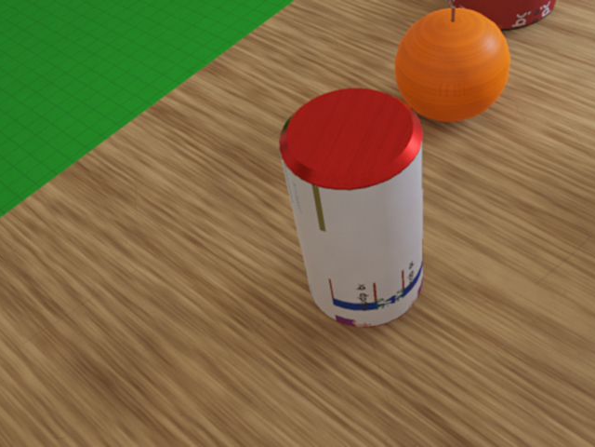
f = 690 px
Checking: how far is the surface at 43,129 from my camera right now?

approx. 69.8 inches

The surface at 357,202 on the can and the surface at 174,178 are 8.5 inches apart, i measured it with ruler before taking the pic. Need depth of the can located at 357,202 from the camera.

approx. 11.9 inches

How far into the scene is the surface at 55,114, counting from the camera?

approx. 71.2 inches

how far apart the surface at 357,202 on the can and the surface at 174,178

8.5 inches

